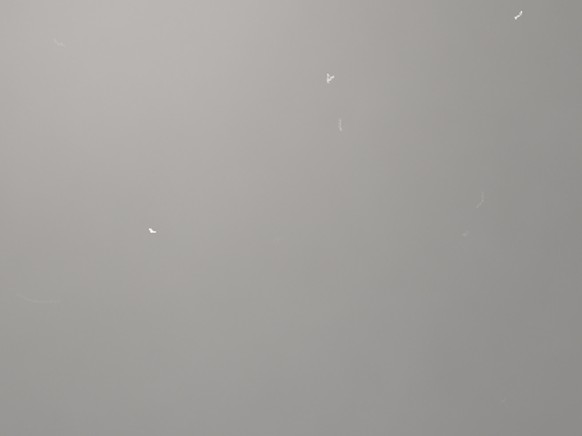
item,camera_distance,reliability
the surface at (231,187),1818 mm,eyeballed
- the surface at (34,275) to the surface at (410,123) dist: 141 mm
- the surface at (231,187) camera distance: 196 mm
